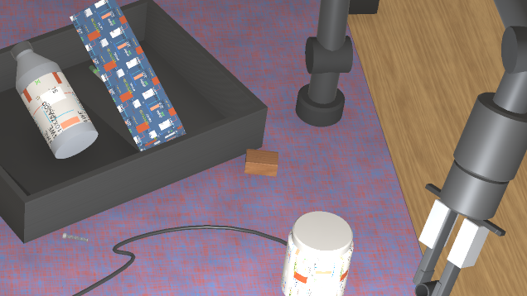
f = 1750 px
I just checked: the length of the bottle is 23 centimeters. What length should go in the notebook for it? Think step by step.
Actual size = 23.0 cm (your figure)
So the length is 23.0 cm.
